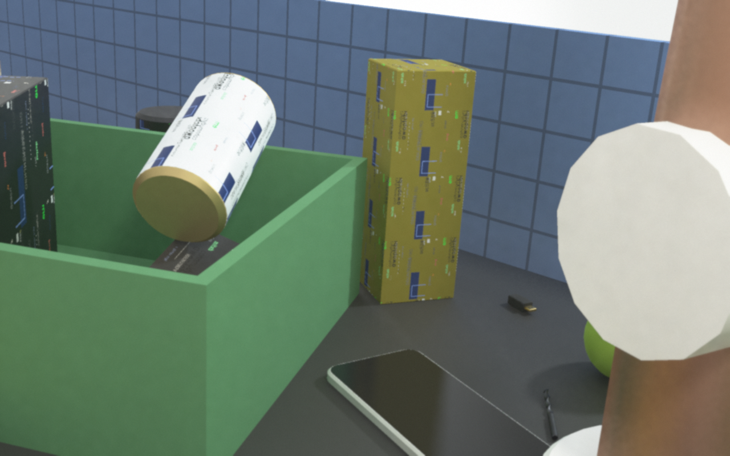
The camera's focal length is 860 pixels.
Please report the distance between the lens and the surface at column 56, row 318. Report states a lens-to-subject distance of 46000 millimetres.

46000 millimetres can't be right. It looks like about 460 millimetres.

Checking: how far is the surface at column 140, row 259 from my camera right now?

Its depth is about 779 millimetres.

